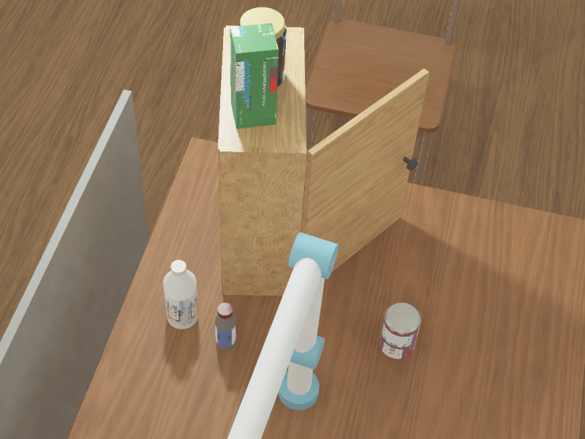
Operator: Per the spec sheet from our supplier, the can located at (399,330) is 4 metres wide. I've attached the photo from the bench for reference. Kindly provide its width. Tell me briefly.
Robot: Roughly 0.07 metres. The 4 metres figure must have the wrong number or unit.
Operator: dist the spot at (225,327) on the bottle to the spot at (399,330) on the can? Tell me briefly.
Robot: Straight line: 0.35 metres.
